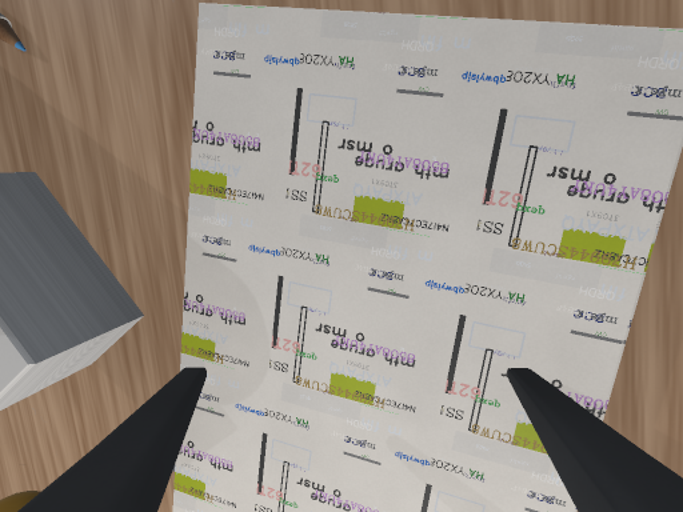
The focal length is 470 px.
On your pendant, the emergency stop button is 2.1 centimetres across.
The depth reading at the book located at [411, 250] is 15.2 centimetres.
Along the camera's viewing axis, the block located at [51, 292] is 17.6 centimetres out.
